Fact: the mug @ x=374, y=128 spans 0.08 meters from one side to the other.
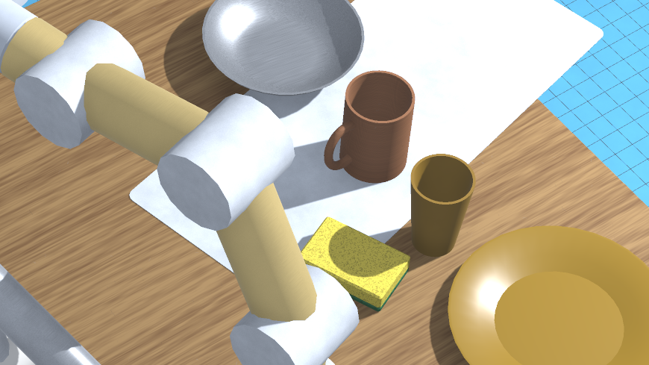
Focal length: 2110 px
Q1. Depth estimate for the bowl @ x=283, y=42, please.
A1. ~2.53 meters

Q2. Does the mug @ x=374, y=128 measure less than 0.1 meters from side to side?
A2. Yes

